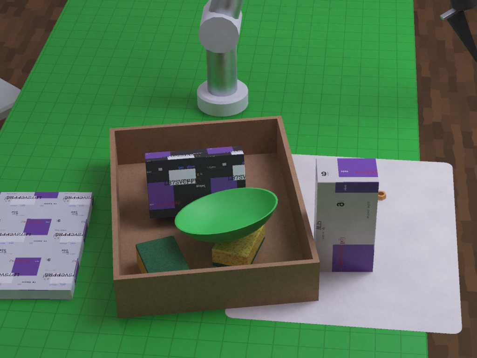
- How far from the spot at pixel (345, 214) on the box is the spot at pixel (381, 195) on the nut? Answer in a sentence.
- It comes to 0.23 metres.
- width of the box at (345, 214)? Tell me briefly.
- Around 0.09 metres across.
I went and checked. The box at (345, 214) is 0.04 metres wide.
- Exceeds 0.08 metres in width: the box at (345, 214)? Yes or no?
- No
